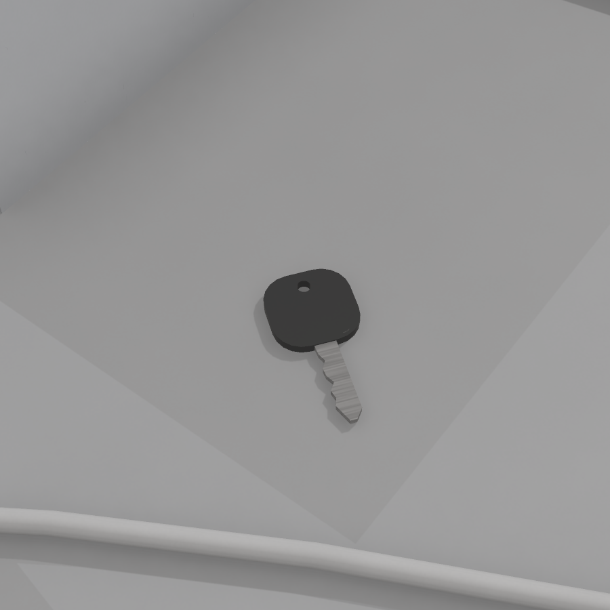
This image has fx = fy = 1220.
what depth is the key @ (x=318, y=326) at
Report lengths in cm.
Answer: 34.2 cm
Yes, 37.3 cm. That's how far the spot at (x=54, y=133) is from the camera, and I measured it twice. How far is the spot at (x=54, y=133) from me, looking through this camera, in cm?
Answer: 37.3 cm
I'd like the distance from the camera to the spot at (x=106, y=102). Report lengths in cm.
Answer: 38.7 cm
